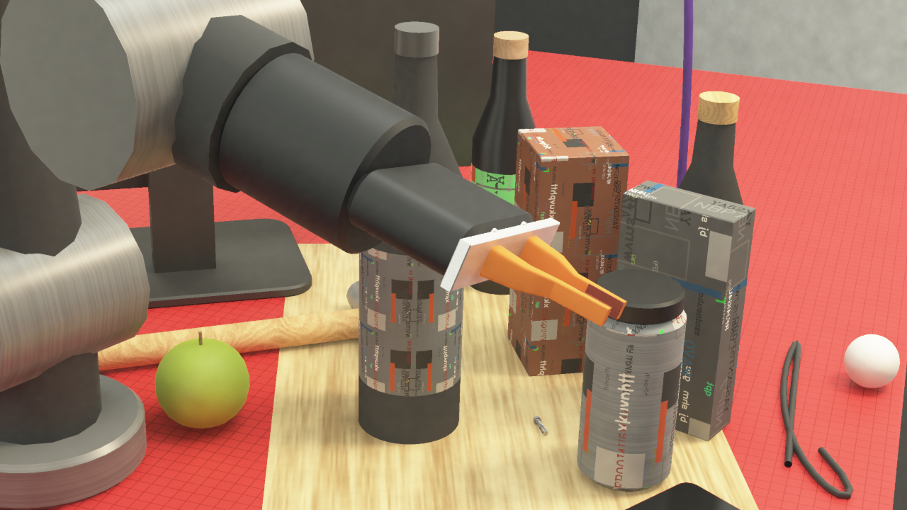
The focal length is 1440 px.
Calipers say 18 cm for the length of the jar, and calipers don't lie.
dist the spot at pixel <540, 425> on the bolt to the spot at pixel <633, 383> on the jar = 15.5 cm.
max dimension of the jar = 18 cm.
